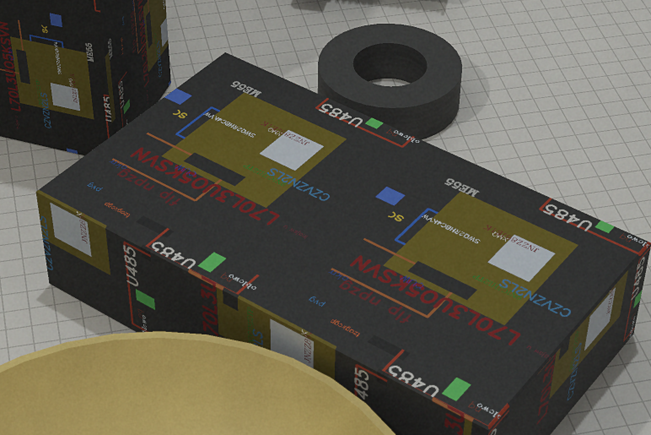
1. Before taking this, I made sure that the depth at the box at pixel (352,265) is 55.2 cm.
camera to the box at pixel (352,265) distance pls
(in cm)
55.2 cm.
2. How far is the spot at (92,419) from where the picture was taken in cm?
53.5 cm.
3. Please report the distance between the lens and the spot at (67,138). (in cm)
66.7 cm.
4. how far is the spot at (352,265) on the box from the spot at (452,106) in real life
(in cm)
15.5 cm.
